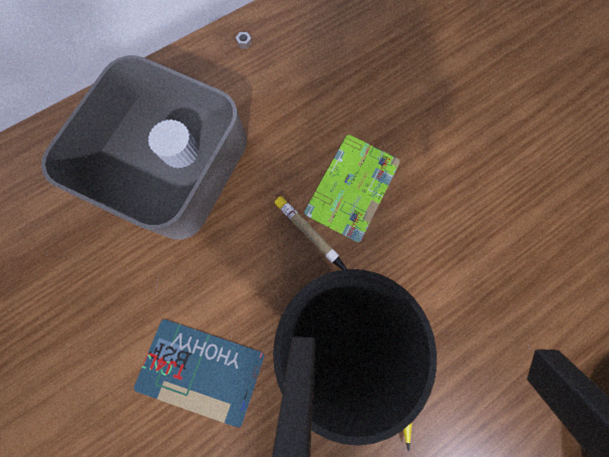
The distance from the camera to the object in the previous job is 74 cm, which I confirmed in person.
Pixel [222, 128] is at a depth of 26.8 cm.
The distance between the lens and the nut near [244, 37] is 28.8 cm.
